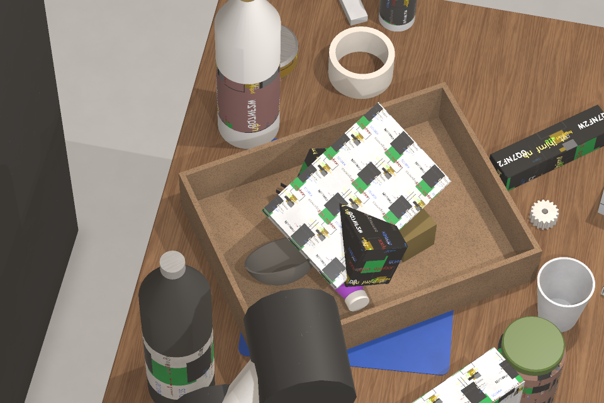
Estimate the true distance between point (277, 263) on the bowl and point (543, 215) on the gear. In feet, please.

1.2 ft

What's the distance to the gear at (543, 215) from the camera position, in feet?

8.8 ft

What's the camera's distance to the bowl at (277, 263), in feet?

8.7 ft

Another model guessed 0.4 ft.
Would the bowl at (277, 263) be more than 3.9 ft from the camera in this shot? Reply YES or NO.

YES

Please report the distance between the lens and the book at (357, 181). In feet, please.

8.4 ft

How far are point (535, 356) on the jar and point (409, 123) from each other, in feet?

1.6 ft

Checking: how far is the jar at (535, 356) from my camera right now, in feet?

8 ft

